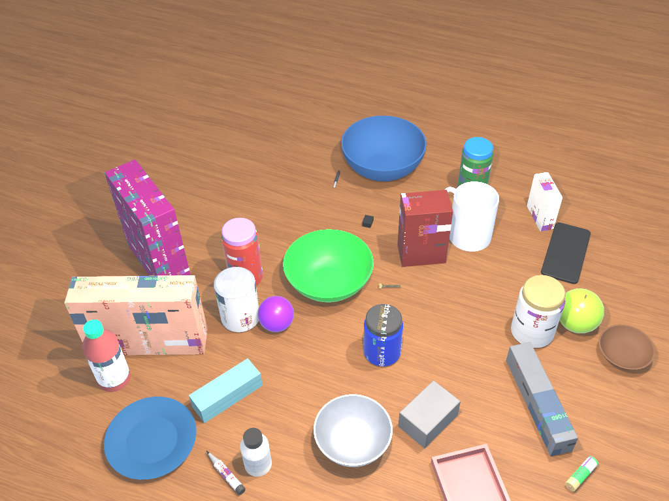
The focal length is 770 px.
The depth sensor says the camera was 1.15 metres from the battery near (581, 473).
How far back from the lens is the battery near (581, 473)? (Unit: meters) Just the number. 1.15
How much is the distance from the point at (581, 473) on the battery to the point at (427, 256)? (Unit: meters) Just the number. 0.47
